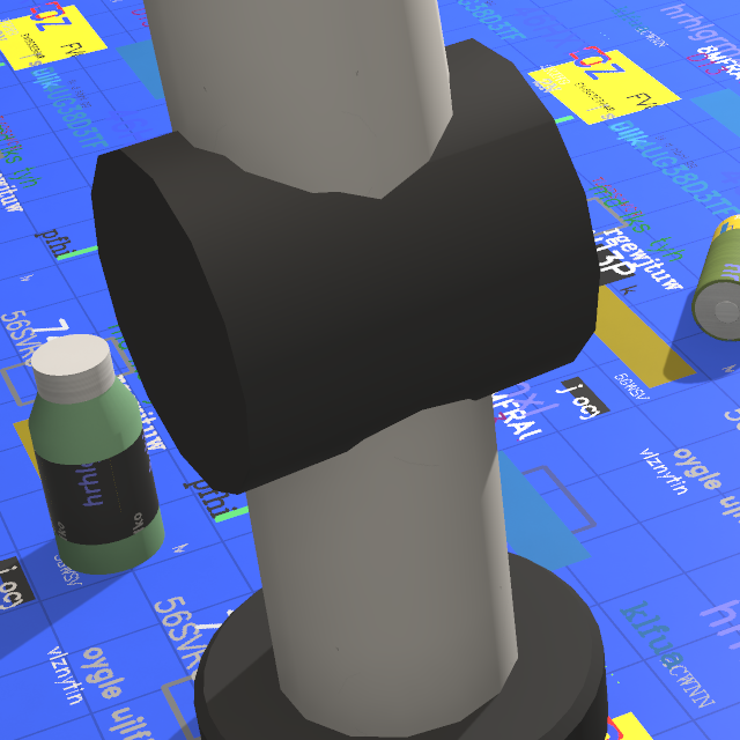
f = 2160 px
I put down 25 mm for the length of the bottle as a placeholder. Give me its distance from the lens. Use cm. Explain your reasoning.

Physical size ≈ 9.8 cm
Opposite edges: (65, 335), (118, 571)
Apparent size = √((118 − 65)² + (571 − 335)²) = 242 px
Distance from the camera = focal length × physical size ÷ apparent size = 2160 × 9.8 ÷ 242 = 87.5 cm
